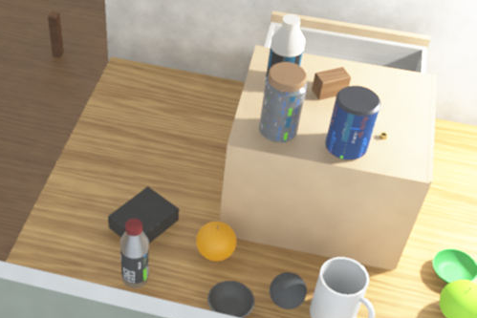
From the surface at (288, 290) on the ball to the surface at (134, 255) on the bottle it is 0.28 m.
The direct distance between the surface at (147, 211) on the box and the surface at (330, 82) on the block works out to 0.43 m.
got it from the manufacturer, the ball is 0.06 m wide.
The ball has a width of 0.06 m.
